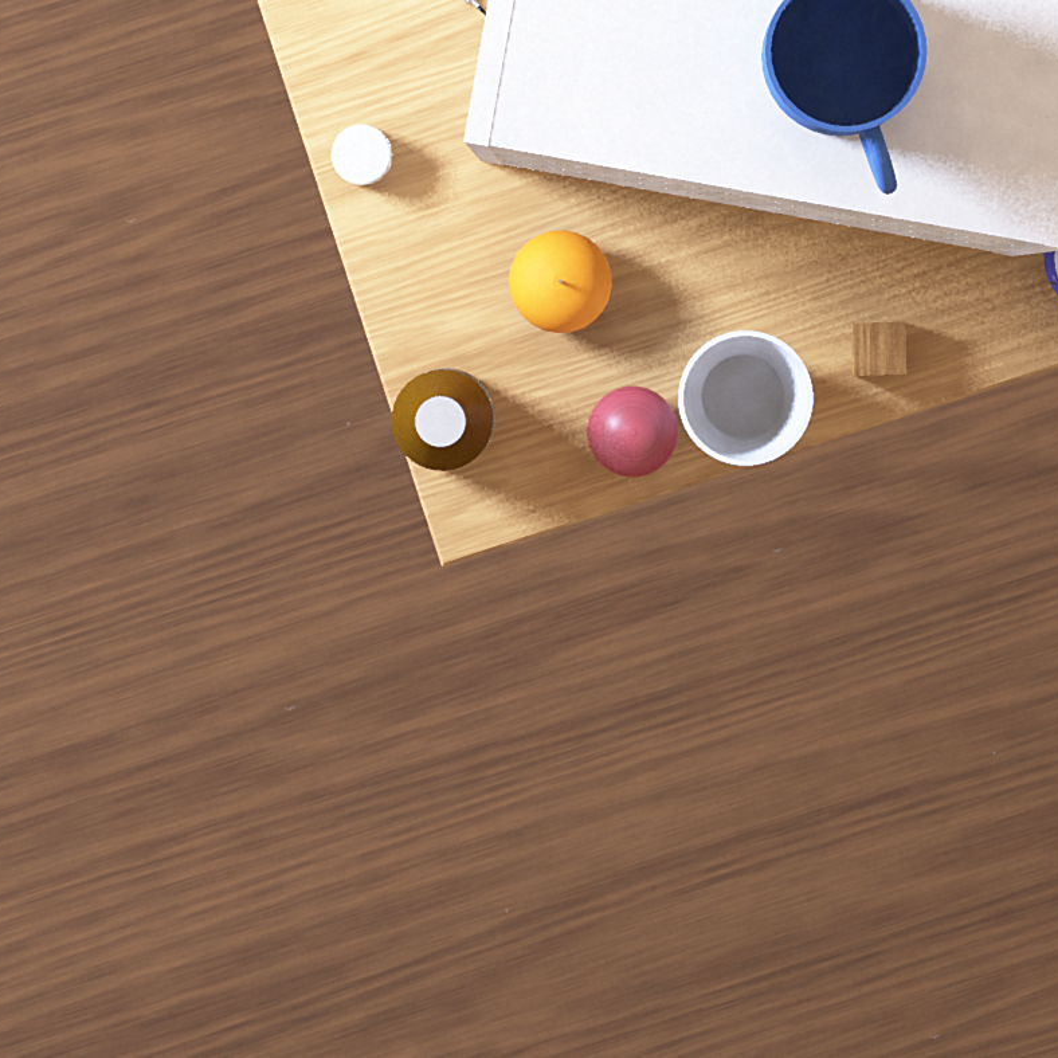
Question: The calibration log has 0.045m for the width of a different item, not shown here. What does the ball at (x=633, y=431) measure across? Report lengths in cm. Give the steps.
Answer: Depth ≈ 474.5 cm
Edge pixels: (600, 463), (664, 399)
Size in pixels = sqrt((664 - 600)^2 + (463 - 399)^2) = 91 px
Focal length ≈ 7710 px
Actual size = depth * size in pixels / focal length = 474.5 * 91 / 7710 = 5.6 cm
